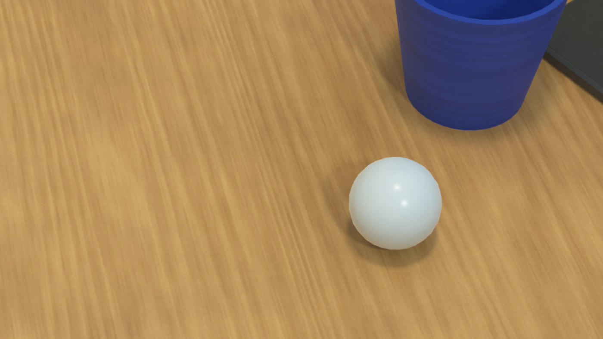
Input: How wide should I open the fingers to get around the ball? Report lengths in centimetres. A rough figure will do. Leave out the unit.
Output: 4
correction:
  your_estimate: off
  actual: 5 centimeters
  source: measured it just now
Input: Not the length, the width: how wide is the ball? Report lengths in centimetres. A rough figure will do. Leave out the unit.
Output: 5
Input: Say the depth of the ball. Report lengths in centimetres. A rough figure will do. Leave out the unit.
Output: 73
